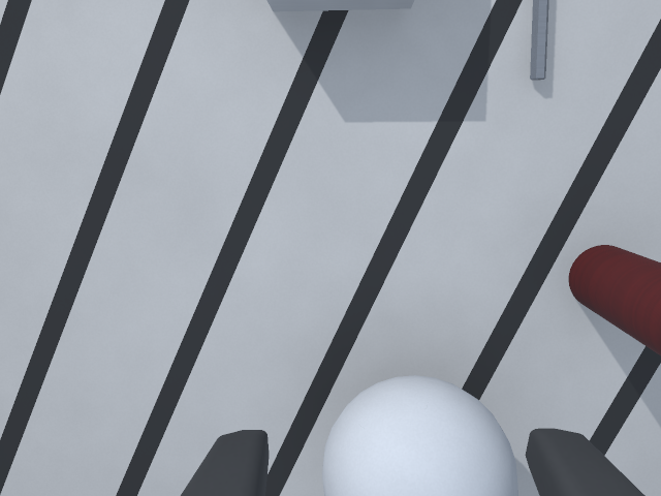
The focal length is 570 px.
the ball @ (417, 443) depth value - 0.175 m
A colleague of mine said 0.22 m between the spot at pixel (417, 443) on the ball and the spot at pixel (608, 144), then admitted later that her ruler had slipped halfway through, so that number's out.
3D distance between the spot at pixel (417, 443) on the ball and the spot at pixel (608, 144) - 0.129 m
